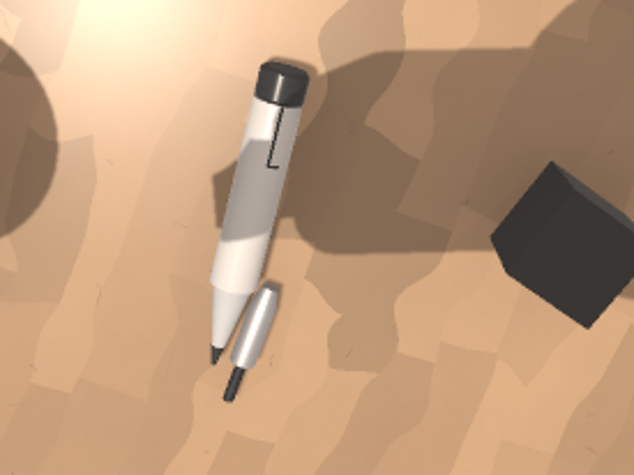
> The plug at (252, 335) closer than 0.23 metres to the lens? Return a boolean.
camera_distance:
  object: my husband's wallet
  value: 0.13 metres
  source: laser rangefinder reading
False
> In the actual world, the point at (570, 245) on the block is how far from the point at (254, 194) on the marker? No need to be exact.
0.08 metres
